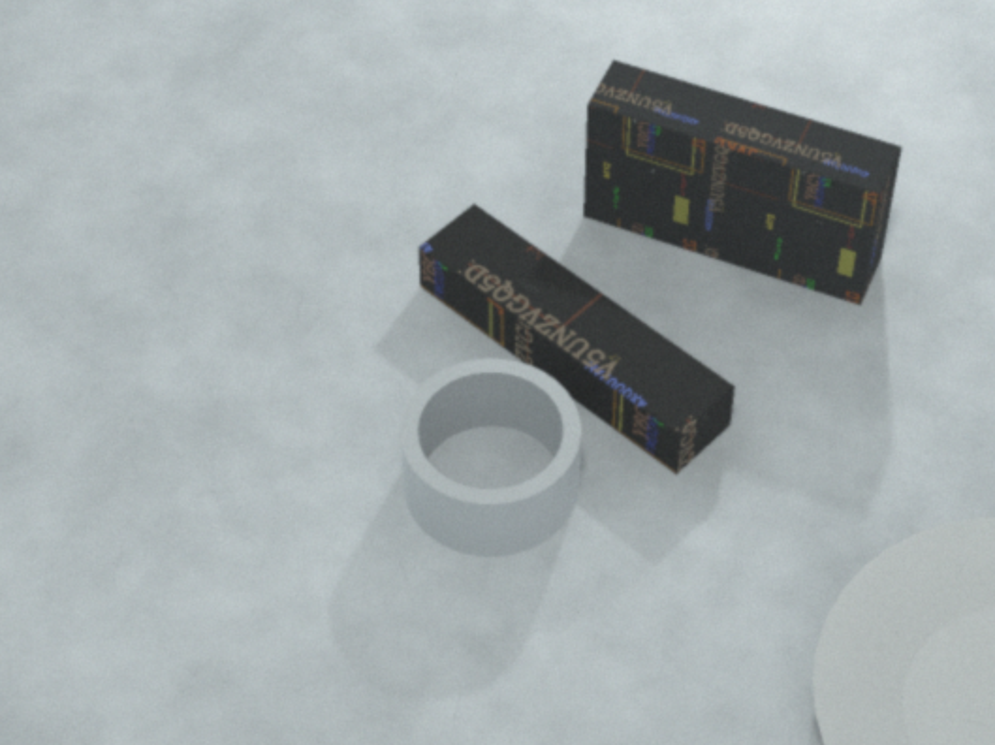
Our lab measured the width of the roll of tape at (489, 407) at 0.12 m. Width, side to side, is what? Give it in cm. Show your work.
Physical span = 12.0 cm (given)
So the width is 12.0 cm.
